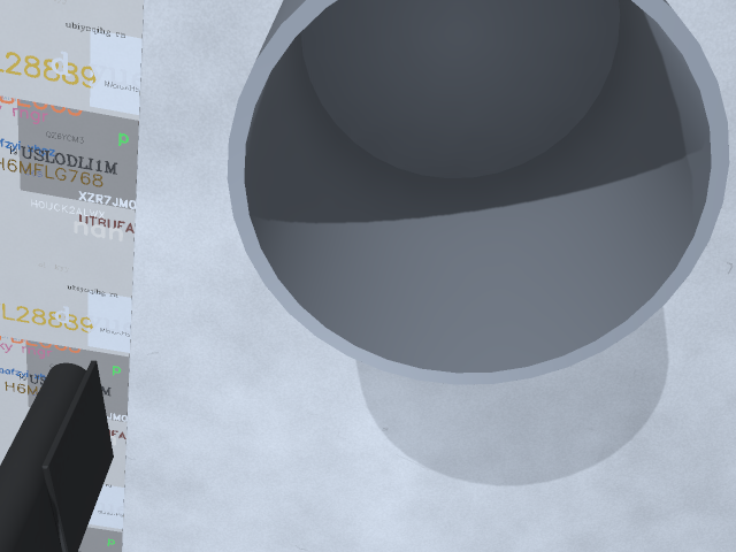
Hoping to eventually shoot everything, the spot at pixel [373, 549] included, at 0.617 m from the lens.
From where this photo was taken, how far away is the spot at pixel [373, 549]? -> 0.348 m.
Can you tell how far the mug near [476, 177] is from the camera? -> 0.258 m.
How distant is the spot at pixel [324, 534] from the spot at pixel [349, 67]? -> 0.182 m.
